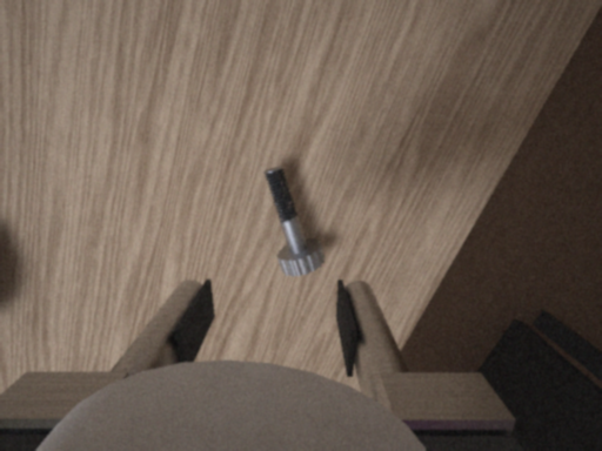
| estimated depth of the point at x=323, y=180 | 236 mm. |
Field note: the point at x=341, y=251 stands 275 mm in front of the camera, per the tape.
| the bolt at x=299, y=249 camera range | 241 mm. |
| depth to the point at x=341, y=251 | 275 mm. |
